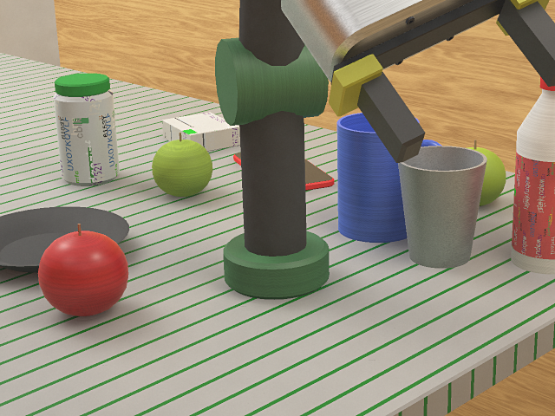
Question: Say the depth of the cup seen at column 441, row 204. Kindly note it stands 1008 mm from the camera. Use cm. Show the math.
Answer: Depth ≈ 100.8 cm (as stated)
No estimate is needed, so the answer is 100.8 cm.
